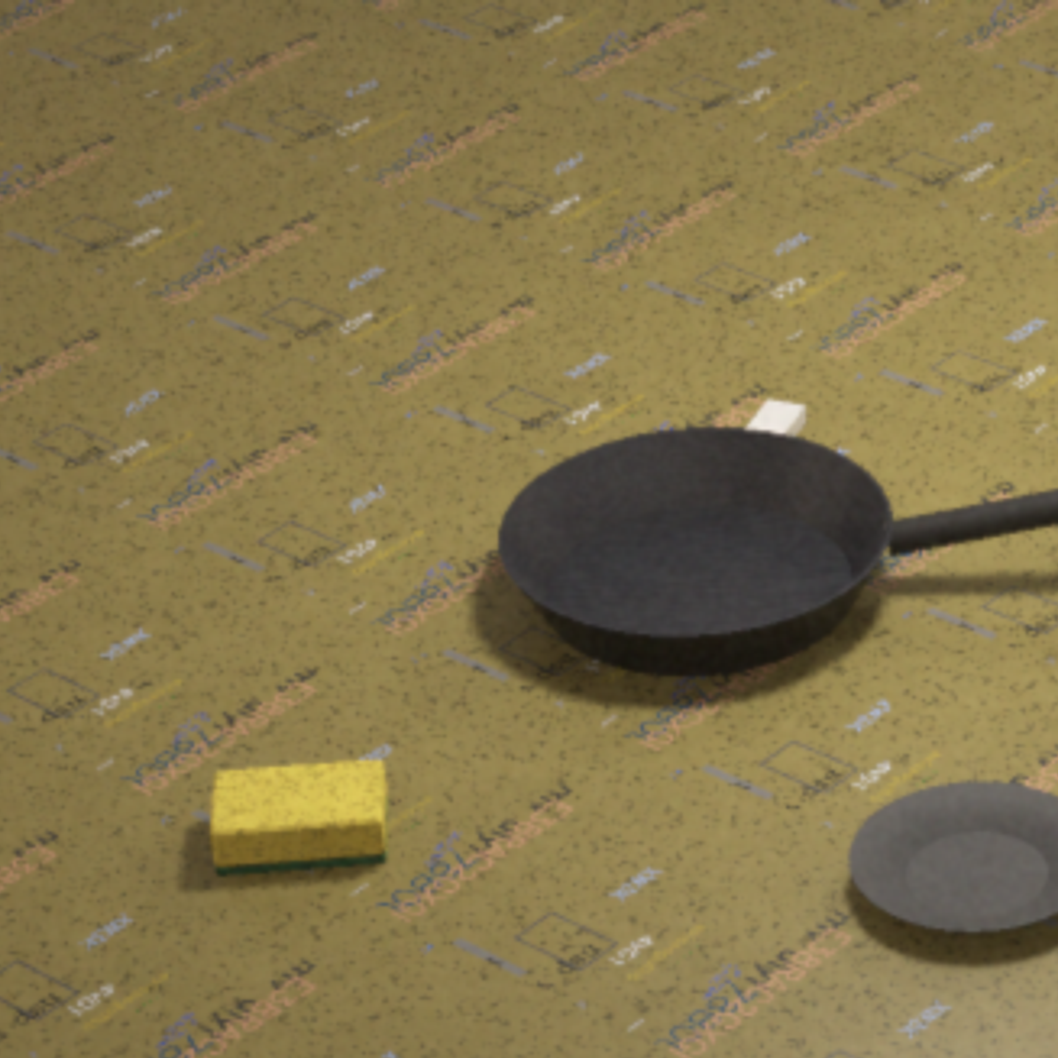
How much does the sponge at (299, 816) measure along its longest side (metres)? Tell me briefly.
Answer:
around 0.1 meters
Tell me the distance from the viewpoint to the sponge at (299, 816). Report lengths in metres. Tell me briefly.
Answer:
About 2.58 meters from the camera.
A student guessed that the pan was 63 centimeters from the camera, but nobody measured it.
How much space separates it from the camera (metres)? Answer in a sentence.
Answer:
The depth is 2.85 meters.
